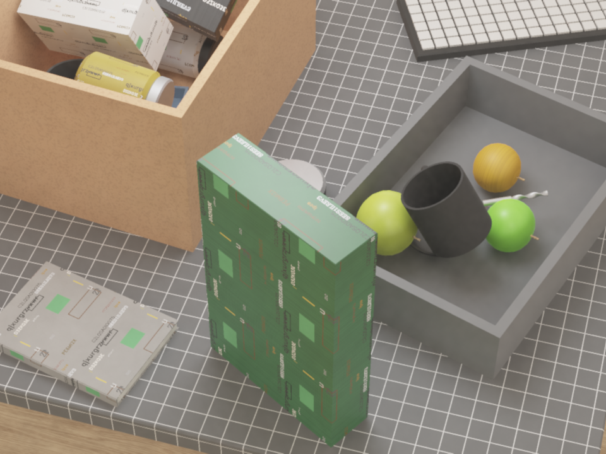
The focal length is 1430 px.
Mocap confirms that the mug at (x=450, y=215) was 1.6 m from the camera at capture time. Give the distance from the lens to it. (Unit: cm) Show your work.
Depth ≈ 160.0 cm (your figure)
So the depth is 160.0 cm.
